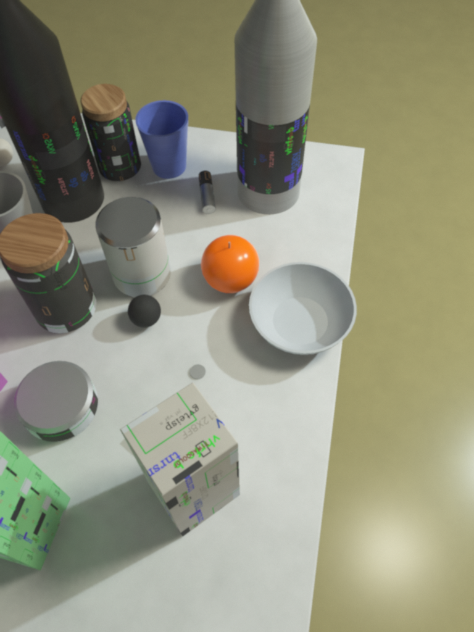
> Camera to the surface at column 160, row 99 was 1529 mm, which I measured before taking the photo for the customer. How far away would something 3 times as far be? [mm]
4587 mm.
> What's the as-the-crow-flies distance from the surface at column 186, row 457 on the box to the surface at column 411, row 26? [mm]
~1666 mm.
